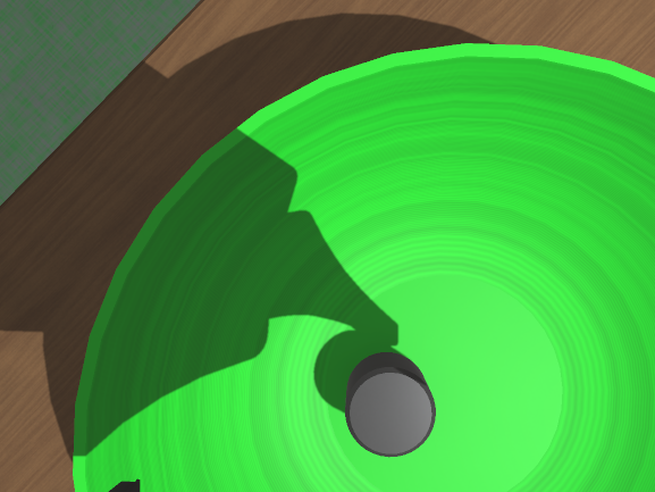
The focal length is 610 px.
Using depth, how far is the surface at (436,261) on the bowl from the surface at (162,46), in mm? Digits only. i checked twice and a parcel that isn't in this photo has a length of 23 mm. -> 121
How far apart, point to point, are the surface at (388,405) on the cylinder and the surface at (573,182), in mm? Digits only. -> 87
